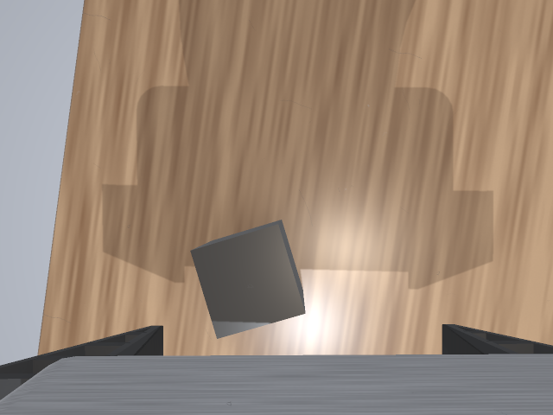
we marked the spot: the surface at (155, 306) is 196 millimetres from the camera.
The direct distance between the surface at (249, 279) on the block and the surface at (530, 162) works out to 161 millimetres.
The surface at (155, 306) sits 196 millimetres from the camera.
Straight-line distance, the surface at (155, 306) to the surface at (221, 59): 143 millimetres.
